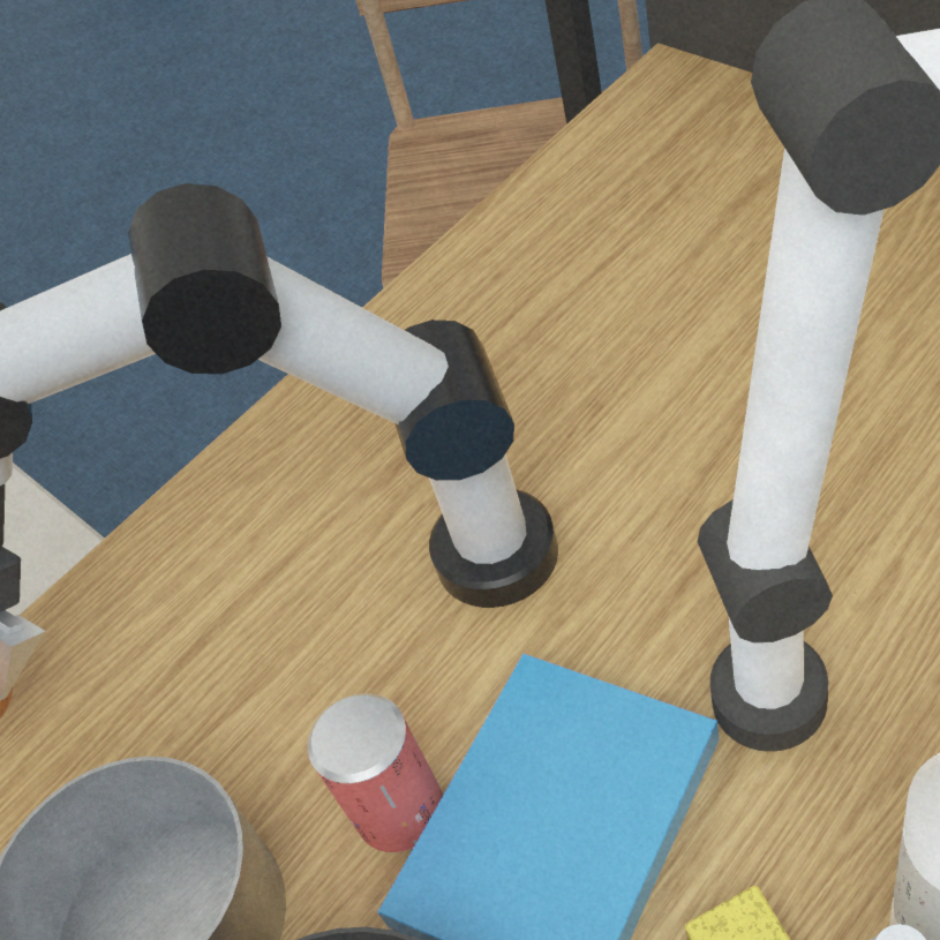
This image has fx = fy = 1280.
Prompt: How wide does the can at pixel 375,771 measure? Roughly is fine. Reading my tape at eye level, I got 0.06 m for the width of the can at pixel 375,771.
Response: 0.06 m

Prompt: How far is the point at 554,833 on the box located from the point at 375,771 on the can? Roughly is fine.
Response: 0.13 m

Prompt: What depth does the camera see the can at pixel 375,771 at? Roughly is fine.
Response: 0.77 m

